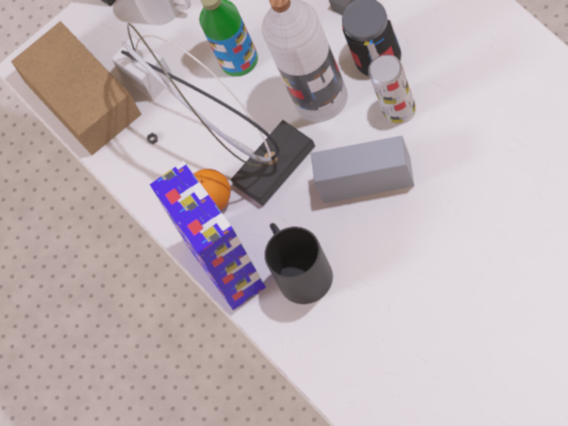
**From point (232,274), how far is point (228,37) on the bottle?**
0.4 m

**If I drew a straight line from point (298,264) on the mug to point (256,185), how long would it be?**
0.15 m

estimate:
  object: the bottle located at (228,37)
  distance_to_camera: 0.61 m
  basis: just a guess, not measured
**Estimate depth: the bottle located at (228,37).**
3.49 m

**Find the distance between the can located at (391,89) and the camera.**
3.4 m

